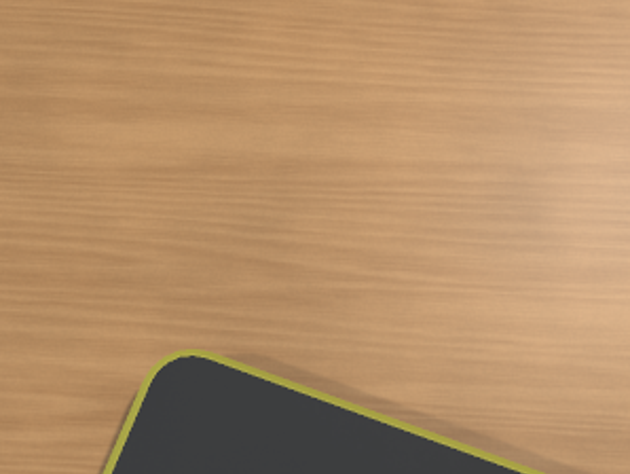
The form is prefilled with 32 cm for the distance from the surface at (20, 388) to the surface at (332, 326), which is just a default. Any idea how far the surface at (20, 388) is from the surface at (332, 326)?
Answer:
6.9 cm
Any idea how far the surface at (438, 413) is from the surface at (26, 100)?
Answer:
12.1 cm
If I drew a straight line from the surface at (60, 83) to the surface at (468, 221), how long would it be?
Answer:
10.3 cm
